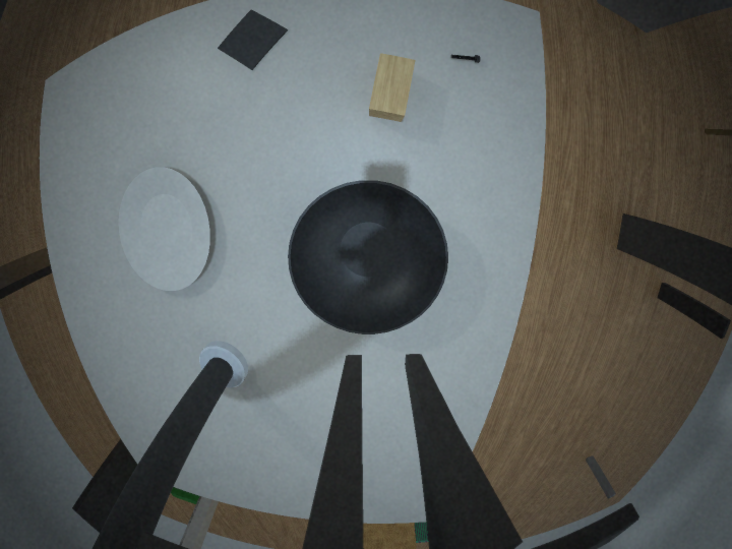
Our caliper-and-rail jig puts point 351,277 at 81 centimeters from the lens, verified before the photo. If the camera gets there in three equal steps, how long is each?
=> 27 centimeters
